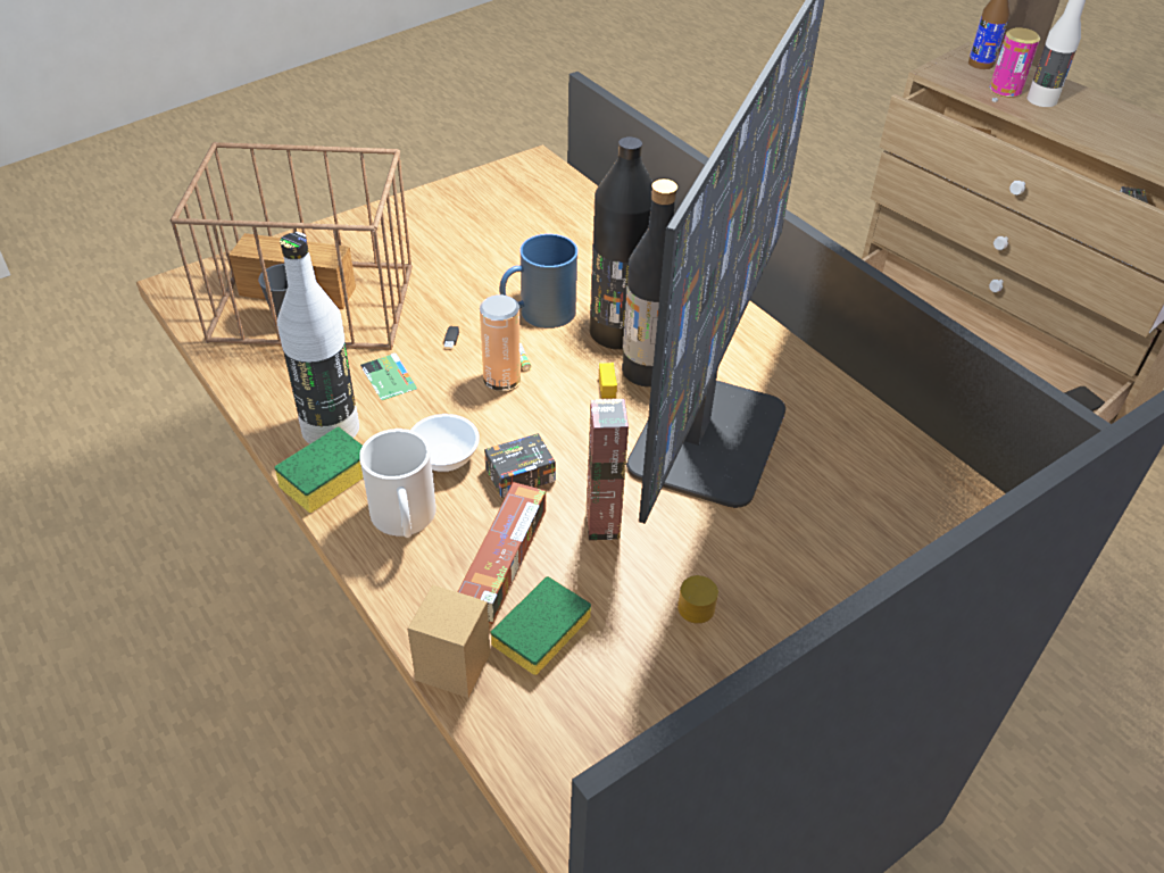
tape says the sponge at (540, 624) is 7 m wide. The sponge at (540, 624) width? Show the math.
7 m can't be right, so I'll go by the picture.
Distance from the camera ≈ 117.3 cm
Edge pixels: (519, 604), (563, 645)
Size in the image = √((563 - 519)² + (645 - 604)²) = 60 px
Focal length ≈ 1060 px
True size = distance from the camera × size in the image / focal length = 117.3 × 60 / 1060 = 6.6 cm
